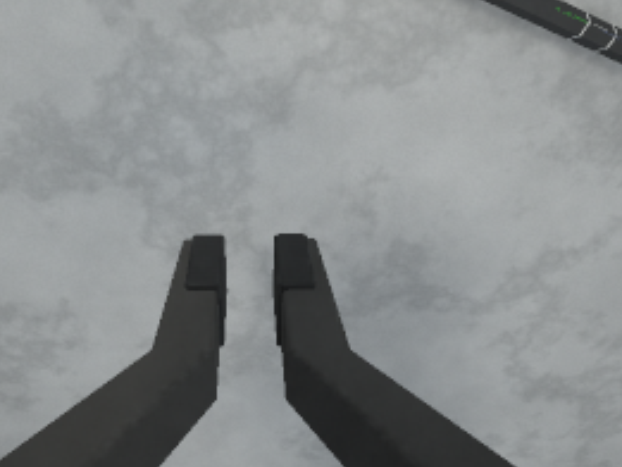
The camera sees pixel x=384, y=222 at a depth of 18.3 cm.
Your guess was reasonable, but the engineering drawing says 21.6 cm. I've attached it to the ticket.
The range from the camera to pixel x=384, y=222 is 21.6 cm.
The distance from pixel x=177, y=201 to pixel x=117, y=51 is 6.4 cm.
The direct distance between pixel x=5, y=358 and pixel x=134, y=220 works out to 10.9 cm.
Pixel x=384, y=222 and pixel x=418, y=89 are 5.9 cm apart.
